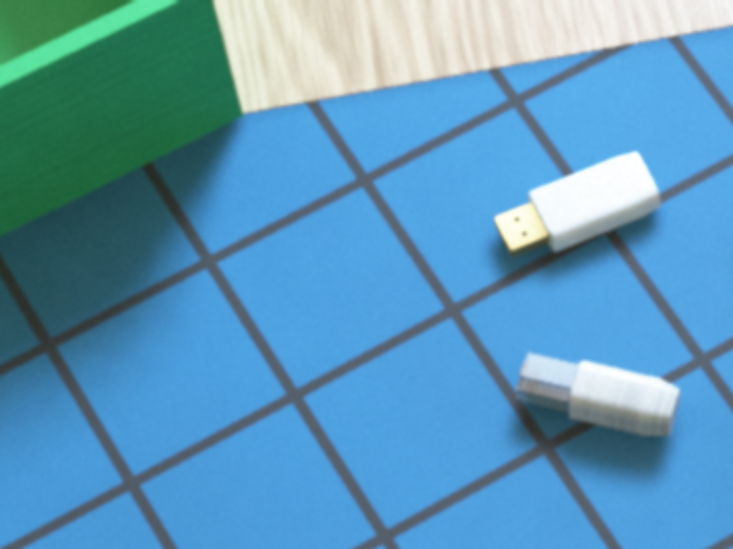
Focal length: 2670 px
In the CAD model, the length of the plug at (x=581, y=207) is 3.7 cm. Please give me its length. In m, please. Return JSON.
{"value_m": 0.037}
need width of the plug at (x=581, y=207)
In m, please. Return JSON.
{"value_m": 0.015}
